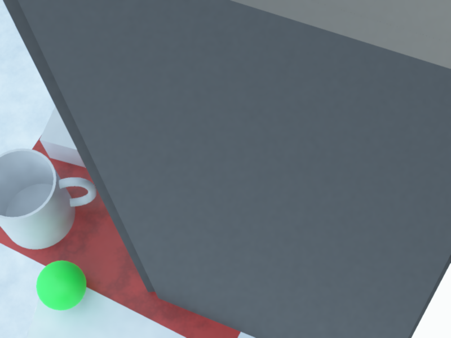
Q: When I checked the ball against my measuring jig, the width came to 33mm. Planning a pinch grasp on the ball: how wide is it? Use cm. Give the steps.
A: Real size ≈ 3.3 cm, as given
So the width is 3.3 cm.
